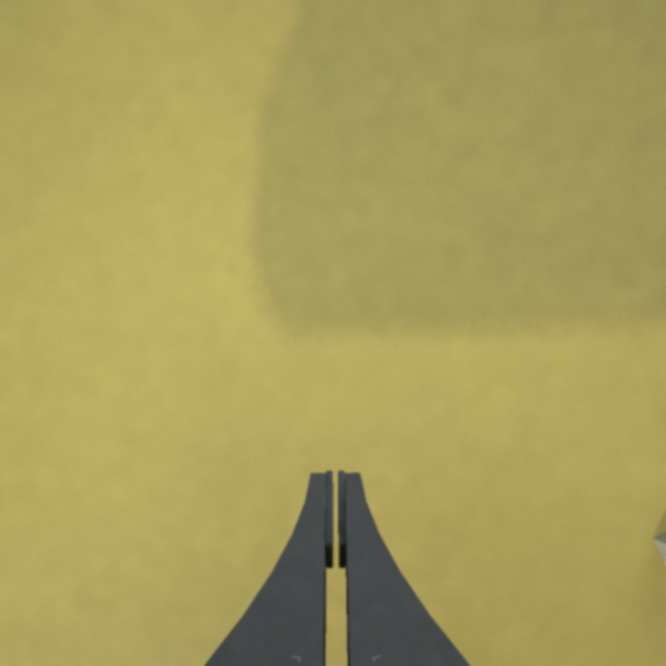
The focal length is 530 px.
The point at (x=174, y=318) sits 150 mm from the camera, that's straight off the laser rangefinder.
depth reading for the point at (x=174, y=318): 150 mm
